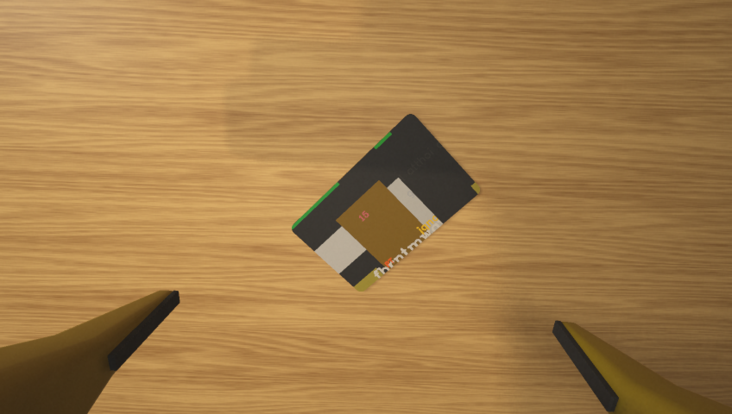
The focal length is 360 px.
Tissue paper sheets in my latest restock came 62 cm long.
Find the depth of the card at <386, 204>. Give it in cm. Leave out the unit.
18.7
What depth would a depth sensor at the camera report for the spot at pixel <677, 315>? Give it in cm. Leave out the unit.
20.6
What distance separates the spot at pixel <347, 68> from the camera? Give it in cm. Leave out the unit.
16.8
